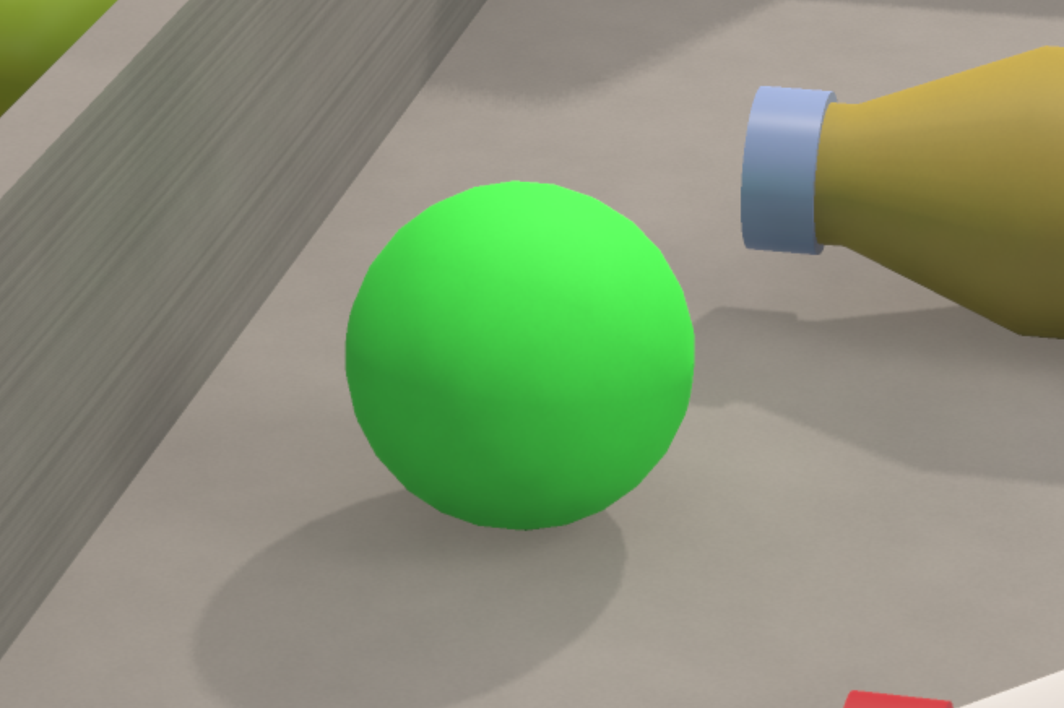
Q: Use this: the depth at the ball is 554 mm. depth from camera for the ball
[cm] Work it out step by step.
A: Distance from the camera ≈ 55.4 cm (as stated)
Answer: 55.4 cm
